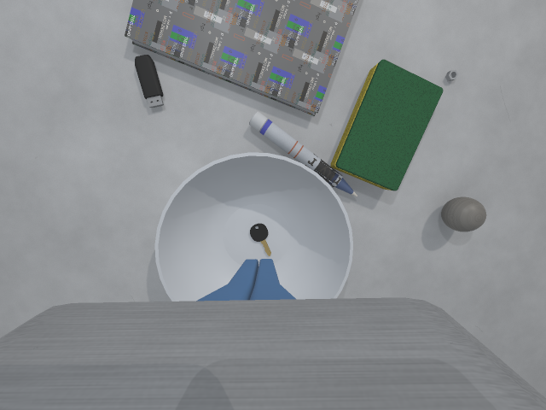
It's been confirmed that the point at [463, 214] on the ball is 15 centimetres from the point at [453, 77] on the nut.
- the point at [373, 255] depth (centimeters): 28
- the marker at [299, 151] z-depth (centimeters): 24
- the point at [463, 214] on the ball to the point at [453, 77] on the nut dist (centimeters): 15
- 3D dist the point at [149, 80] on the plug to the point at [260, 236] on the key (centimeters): 19
